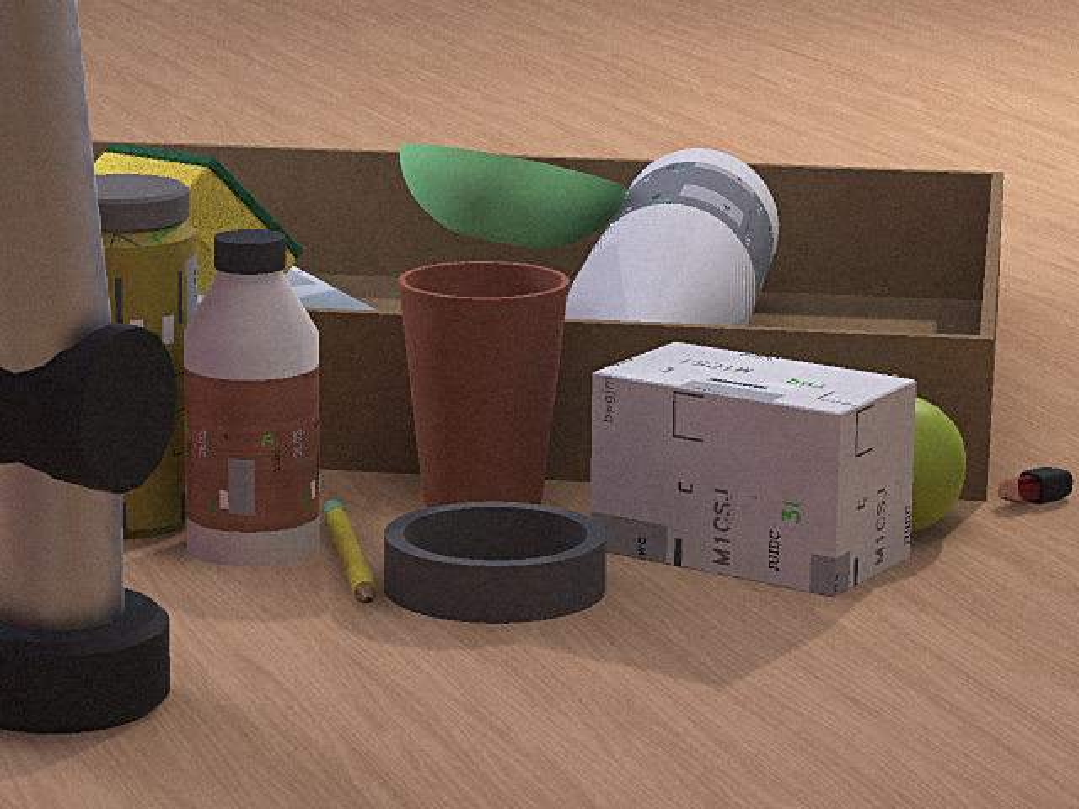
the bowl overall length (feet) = 0.3
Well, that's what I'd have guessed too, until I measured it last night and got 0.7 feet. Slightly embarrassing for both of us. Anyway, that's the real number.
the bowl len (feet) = 0.7
